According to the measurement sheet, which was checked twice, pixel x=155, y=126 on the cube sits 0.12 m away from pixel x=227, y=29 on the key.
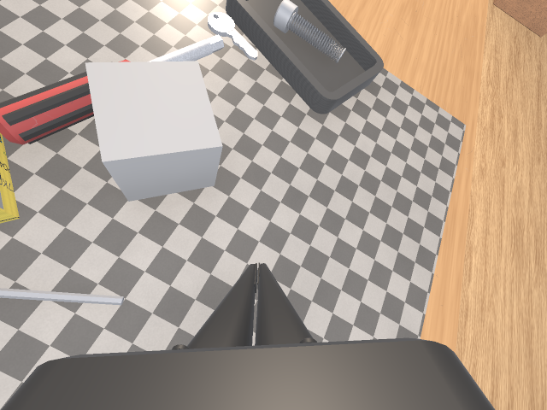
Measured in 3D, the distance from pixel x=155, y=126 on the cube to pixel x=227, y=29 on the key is 0.12 m.
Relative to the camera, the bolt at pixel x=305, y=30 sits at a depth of 0.185 m.
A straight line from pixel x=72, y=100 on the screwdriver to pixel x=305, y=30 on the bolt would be 0.151 m long.
